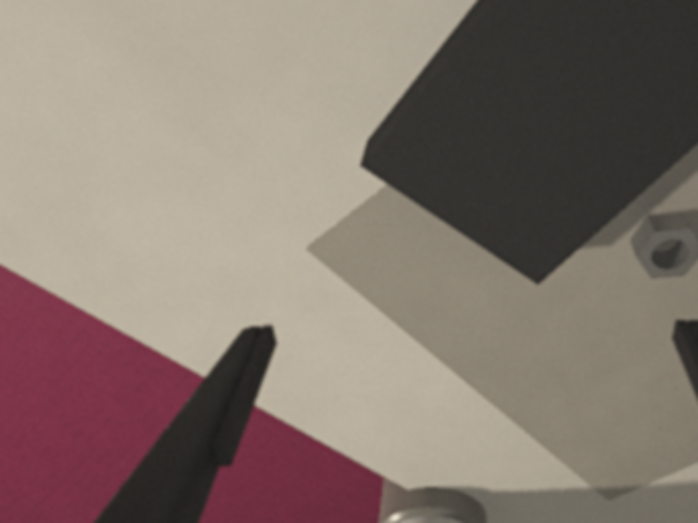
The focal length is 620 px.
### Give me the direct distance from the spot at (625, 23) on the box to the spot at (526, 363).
23.2cm.

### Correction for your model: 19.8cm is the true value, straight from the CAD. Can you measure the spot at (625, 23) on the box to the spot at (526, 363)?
19.8cm.

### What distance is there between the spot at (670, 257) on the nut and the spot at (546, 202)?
8.1cm.

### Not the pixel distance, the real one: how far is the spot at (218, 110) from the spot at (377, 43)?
7.6cm.

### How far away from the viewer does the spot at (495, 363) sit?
34.3cm.

